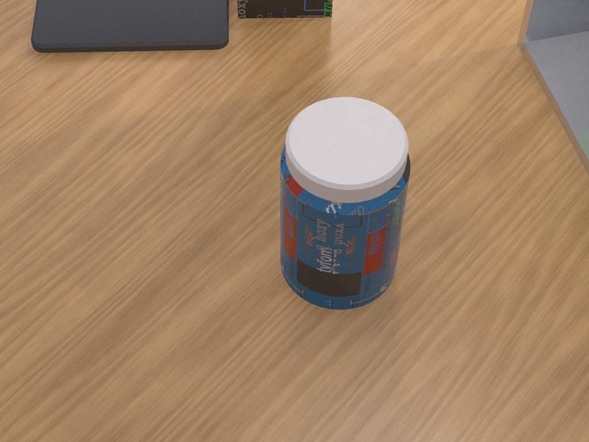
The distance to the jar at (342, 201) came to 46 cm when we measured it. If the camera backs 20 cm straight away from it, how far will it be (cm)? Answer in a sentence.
That comes to 66 cm.
